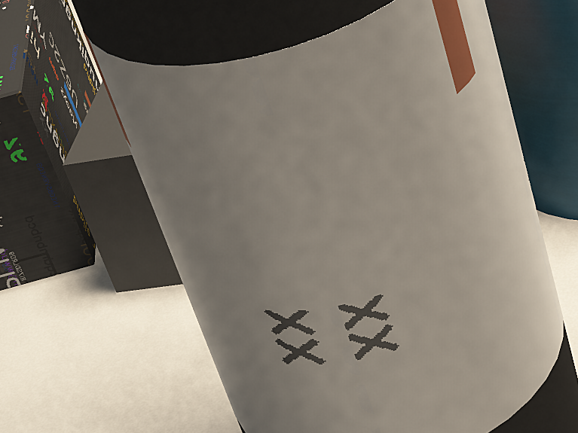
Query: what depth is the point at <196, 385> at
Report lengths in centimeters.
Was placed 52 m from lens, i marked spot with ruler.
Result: 52 m can't be right. It looks like about 51.5 cm.
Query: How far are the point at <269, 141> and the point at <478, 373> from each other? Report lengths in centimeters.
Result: That's roughly 8.2 cm.
